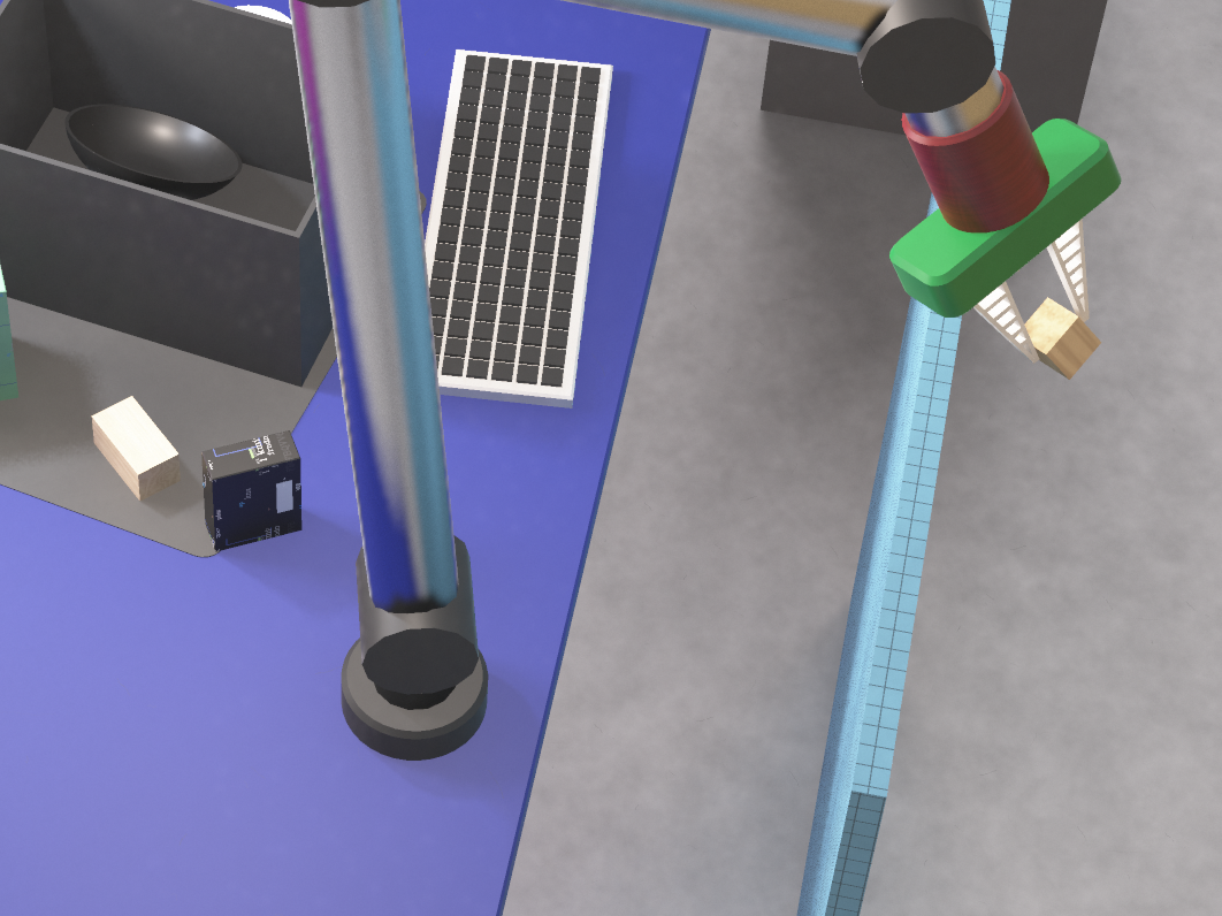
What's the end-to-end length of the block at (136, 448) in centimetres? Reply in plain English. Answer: The longest visible dimension of the block at (136, 448) is 7 cm.
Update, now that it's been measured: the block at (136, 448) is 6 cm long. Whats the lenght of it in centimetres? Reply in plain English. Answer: The overall length of the block at (136, 448) works out to 6 cm.
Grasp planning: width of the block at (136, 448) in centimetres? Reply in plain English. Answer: The width across the block at (136, 448) works out to 4 cm.
